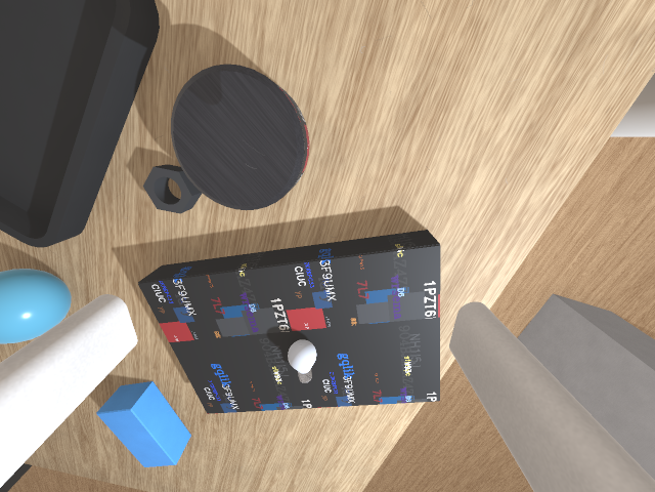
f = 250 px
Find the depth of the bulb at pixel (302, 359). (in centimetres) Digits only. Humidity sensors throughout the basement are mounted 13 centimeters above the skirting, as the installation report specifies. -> 20.1
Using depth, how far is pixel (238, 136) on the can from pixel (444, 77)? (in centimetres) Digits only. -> 13.8
